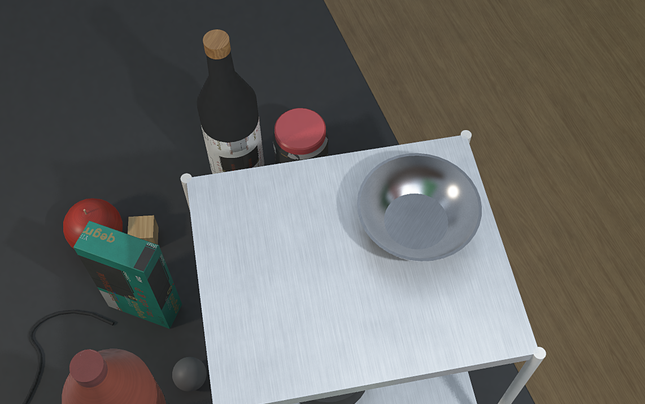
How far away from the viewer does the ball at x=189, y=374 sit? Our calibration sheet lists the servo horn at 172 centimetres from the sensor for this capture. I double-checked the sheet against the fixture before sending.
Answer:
97.4 centimetres.
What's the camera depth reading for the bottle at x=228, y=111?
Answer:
97.5 centimetres.
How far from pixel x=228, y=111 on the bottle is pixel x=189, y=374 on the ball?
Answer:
32.7 centimetres.
